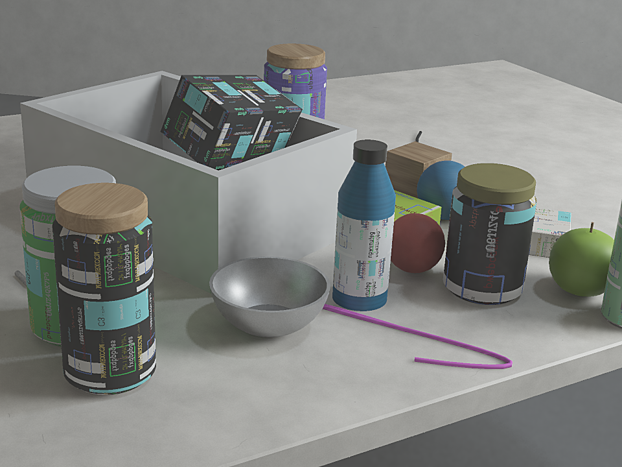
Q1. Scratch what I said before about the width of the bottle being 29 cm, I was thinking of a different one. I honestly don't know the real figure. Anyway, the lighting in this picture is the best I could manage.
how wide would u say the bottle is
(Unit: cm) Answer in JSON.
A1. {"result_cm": 5.1}

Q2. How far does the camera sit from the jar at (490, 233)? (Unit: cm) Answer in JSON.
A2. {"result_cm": 87.8}

